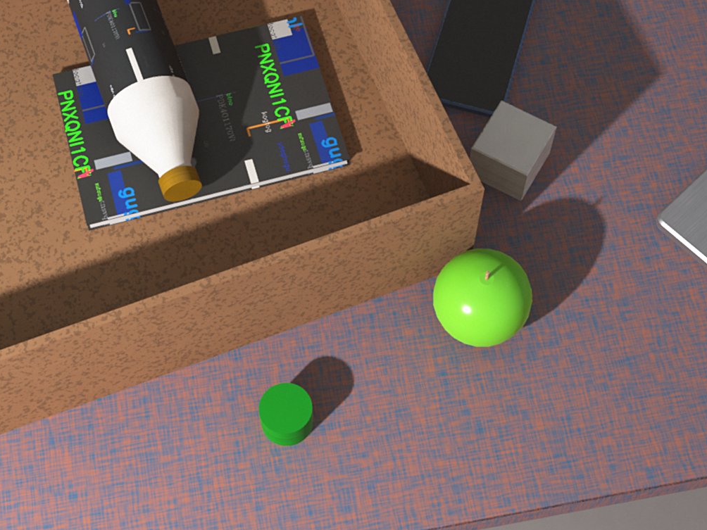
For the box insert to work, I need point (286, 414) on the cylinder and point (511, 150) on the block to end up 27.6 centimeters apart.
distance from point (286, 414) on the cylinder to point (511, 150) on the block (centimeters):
26.9
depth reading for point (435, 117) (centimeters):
93.9
